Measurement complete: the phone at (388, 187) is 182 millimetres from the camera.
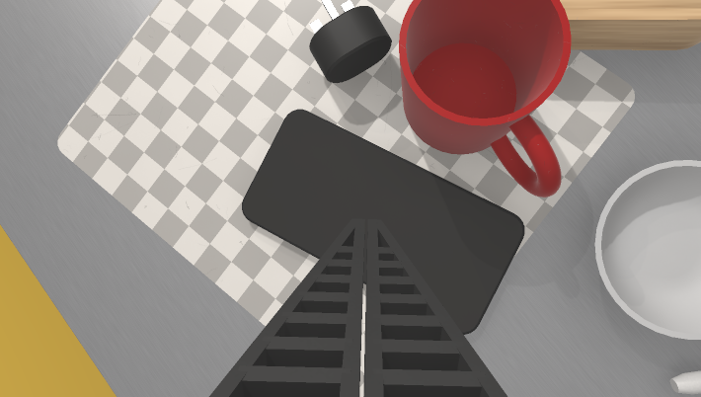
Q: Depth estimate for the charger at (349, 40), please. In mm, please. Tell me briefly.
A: The depth is 167 millimetres.
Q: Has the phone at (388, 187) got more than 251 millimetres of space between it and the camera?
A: no
